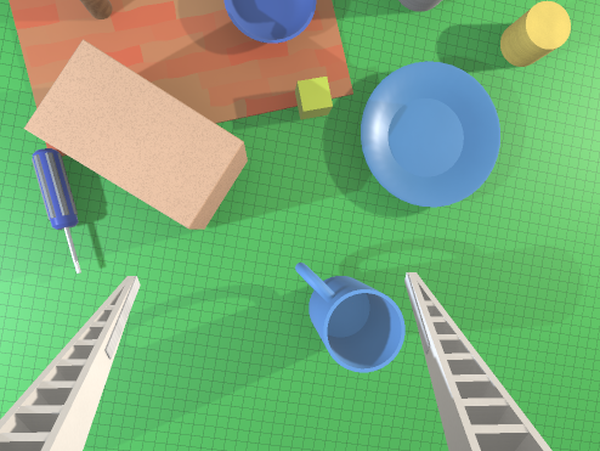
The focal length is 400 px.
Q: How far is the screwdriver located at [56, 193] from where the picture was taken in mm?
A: 365 millimeters
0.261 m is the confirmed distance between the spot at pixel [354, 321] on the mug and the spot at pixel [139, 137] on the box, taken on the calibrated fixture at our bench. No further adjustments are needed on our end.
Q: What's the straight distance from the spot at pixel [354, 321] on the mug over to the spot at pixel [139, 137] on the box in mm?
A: 261 millimeters
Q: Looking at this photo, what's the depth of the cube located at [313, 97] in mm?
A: 381 millimeters
